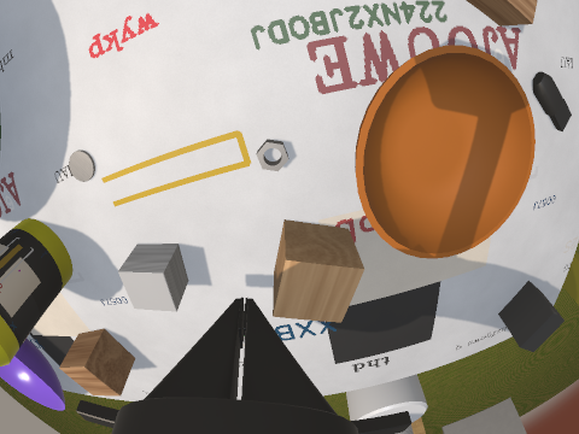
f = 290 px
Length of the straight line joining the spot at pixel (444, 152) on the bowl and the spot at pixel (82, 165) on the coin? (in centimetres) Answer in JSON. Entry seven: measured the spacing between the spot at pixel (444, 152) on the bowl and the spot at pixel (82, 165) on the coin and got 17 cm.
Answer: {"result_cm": 17}
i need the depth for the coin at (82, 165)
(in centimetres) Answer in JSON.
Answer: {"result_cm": 11.2}
